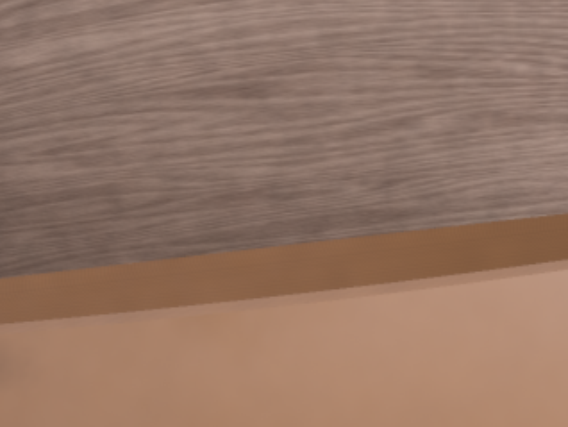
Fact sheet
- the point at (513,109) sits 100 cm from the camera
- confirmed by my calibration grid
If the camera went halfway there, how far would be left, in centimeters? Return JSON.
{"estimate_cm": 50}
